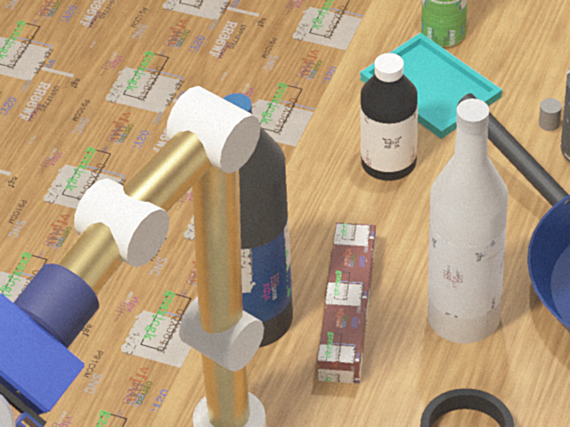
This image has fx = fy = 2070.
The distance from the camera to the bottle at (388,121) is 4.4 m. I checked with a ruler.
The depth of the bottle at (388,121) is 4.4 m.
